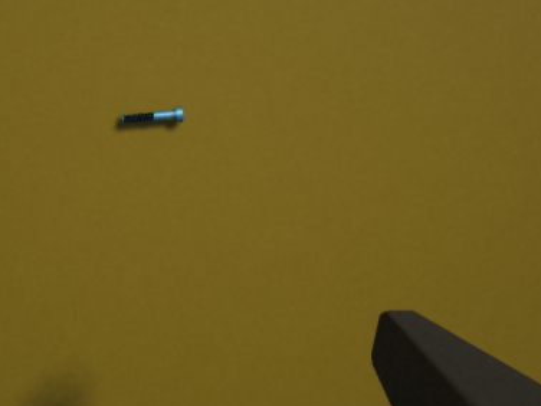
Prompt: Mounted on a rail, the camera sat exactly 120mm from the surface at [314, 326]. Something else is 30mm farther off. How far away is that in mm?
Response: 150mm

